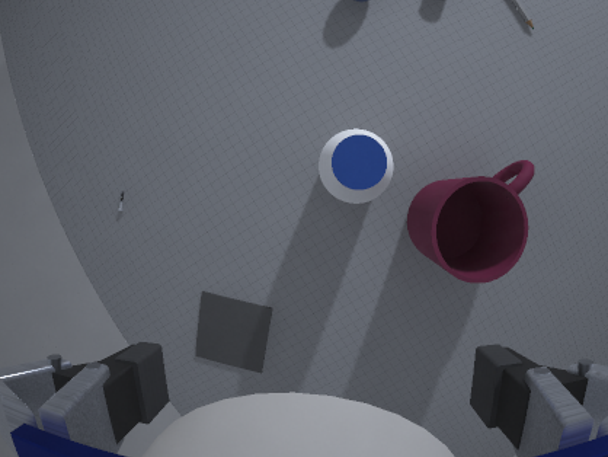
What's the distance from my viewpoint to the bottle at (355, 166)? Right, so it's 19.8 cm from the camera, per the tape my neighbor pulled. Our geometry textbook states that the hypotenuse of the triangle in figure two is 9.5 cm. 19.8 cm
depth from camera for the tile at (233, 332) Approx. 31.8 cm
